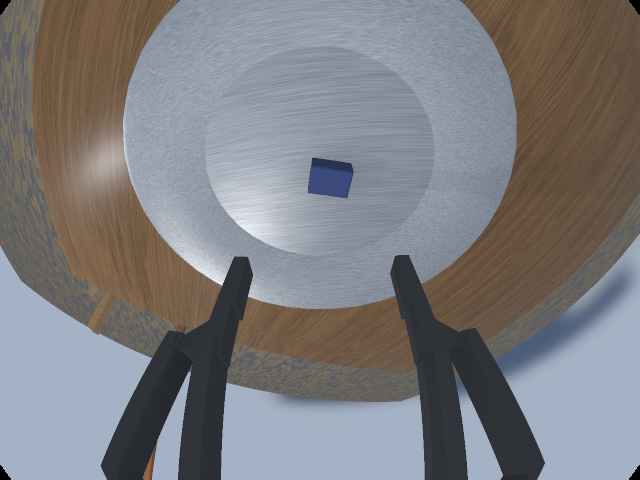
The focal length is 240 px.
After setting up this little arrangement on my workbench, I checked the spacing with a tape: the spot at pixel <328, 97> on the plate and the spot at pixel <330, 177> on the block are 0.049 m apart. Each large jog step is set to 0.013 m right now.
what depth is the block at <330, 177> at The block at <330, 177> sits 0.144 m from the camera.
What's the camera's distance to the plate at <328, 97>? Measured from the camera, the plate at <328, 97> is 0.125 m away.
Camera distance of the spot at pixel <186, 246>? The spot at pixel <186, 246> is at a depth of 0.184 m.
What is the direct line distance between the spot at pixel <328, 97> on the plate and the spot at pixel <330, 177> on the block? The spot at pixel <328, 97> on the plate and the spot at pixel <330, 177> on the block are 0.049 m apart.
